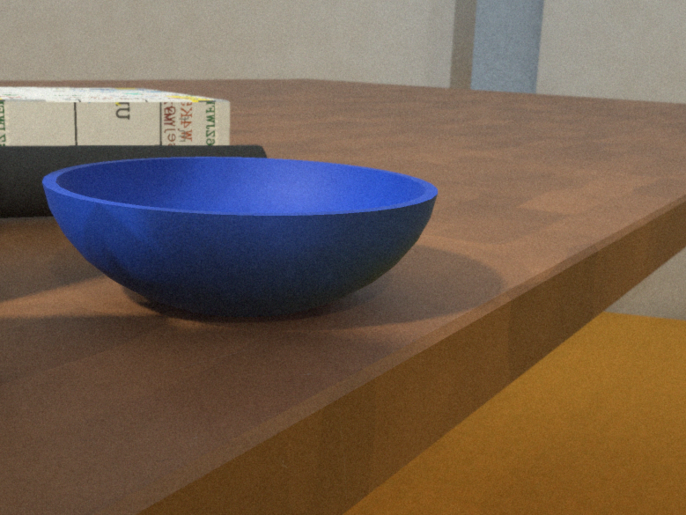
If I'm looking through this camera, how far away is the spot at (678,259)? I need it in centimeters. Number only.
258.9

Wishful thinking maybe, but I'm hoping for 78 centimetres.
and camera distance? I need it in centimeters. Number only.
258.9

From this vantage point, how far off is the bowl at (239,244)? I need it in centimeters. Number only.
18.4

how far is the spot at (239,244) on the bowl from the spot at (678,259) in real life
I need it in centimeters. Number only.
260.1

